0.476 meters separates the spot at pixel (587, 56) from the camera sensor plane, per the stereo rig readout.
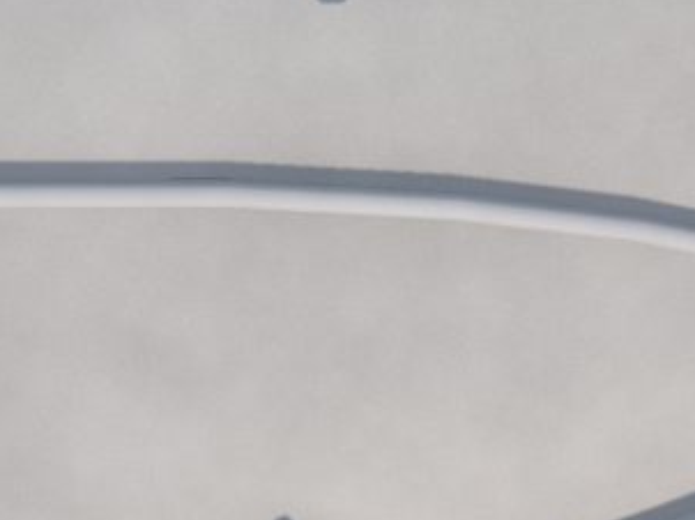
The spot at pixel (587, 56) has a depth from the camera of 0.476 meters.
